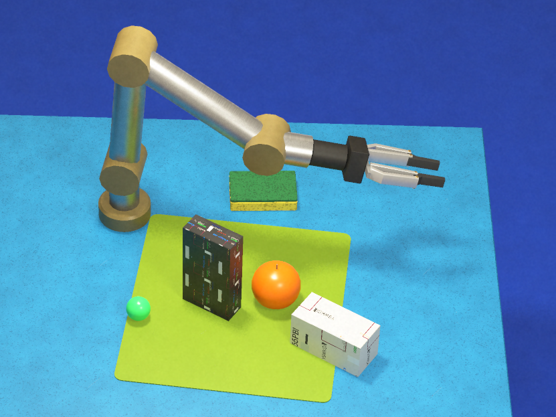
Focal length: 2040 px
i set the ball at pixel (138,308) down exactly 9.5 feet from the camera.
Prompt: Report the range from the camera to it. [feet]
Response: 9.5 feet.

